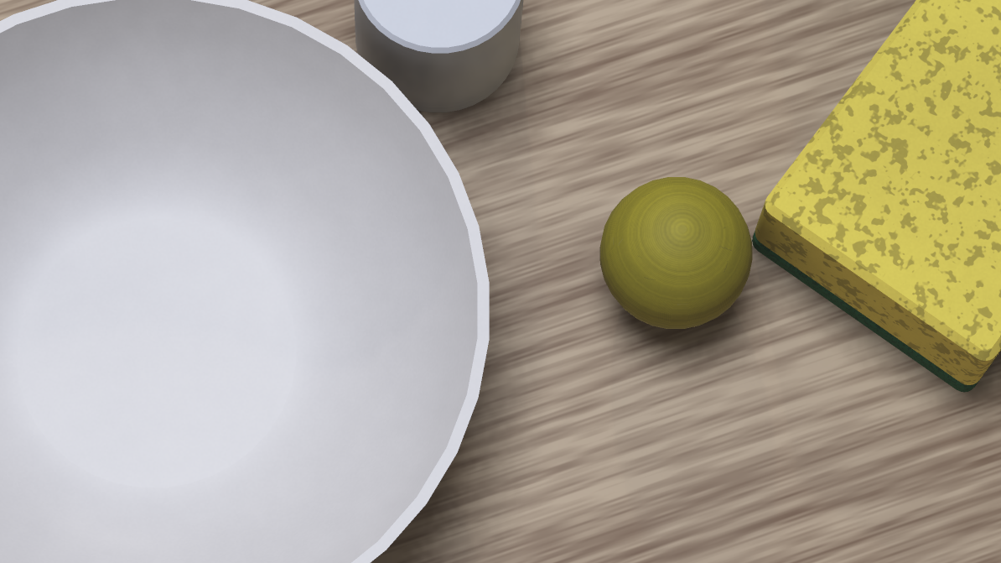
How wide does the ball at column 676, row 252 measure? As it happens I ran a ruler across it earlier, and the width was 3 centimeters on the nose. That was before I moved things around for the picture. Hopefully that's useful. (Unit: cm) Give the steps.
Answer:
Actual size = 3.0 cm (as stated)
There's nothing to calculate: the width is 3.0 cm.
